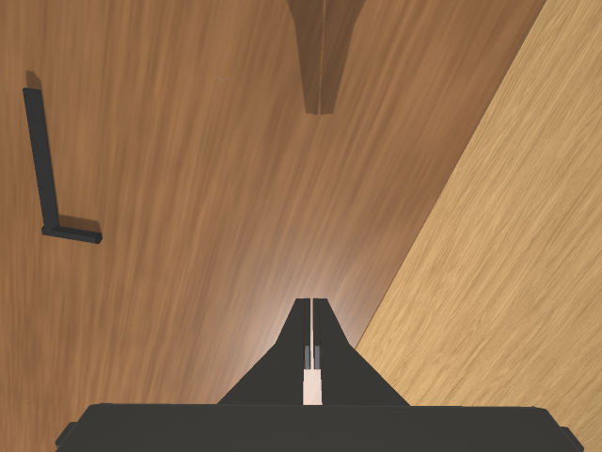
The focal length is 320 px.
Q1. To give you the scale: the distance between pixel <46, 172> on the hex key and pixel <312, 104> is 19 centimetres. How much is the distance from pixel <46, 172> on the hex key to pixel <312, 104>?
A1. 19 centimetres

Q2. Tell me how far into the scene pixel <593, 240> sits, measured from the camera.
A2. 107.3 centimetres

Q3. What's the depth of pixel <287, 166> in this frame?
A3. 21.7 centimetres

